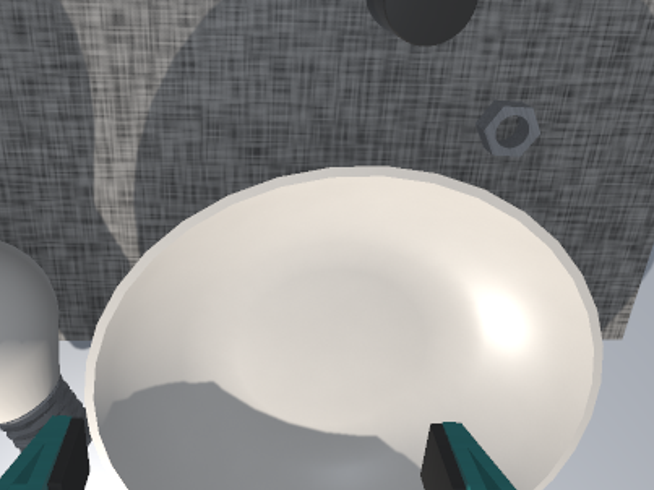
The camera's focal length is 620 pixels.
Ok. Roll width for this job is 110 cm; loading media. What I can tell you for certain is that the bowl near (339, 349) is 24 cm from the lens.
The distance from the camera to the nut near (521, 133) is 21 cm.
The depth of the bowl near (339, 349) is 24 cm.
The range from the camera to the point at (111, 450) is 21 cm.
